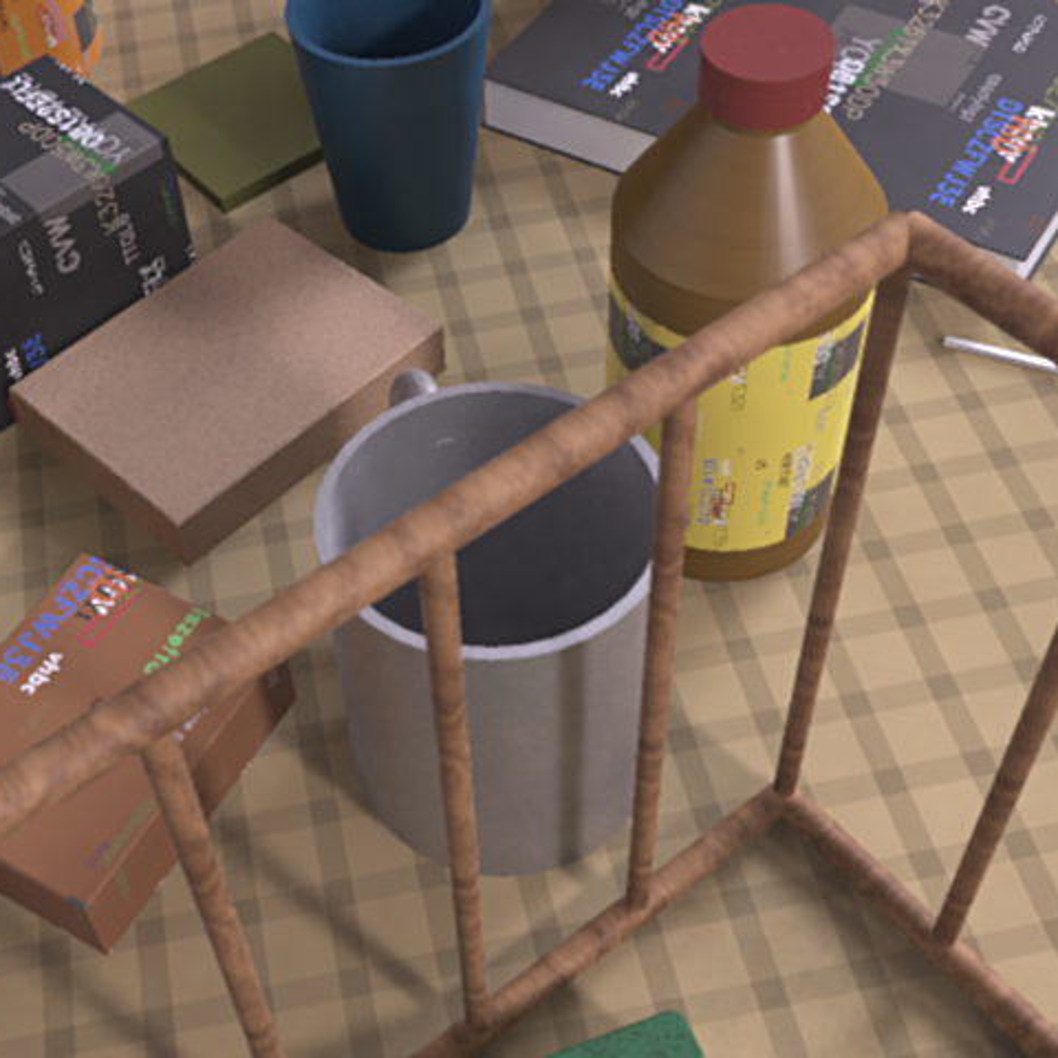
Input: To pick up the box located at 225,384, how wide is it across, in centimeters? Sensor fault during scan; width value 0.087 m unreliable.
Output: 11.2 centimeters
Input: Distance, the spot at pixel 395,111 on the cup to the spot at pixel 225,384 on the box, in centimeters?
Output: 10.2 centimeters
